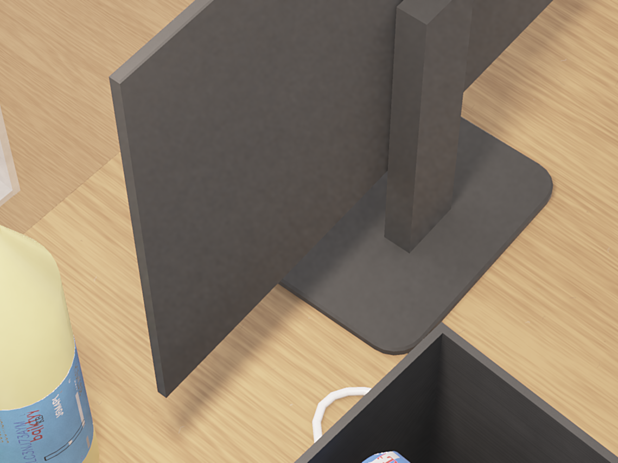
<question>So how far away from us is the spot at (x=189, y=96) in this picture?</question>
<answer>99.4 cm</answer>
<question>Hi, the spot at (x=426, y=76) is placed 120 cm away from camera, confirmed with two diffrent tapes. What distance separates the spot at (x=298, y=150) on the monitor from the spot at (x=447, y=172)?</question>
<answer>21.5 cm</answer>
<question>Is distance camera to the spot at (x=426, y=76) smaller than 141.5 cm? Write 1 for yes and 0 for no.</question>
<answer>1</answer>
